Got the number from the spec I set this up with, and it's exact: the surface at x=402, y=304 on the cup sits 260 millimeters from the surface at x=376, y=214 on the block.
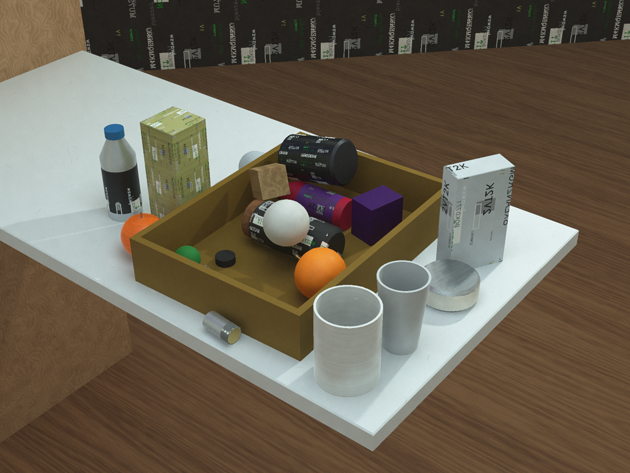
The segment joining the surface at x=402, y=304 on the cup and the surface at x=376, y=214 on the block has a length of 260 millimeters.
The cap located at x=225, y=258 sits 1343 millimeters from the camera.
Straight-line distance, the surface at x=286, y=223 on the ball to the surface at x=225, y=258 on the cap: 133 millimeters.
